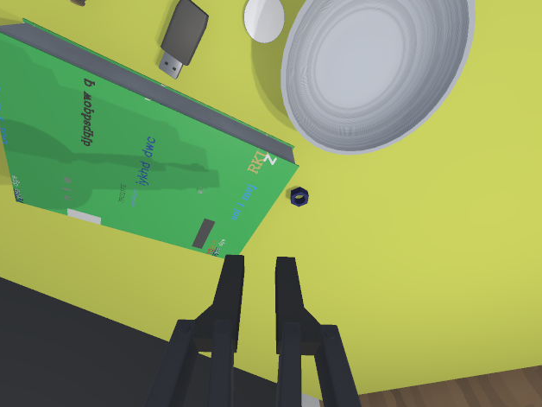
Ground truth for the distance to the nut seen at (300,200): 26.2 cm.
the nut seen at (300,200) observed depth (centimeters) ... 26.2
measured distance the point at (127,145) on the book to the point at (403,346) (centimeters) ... 69
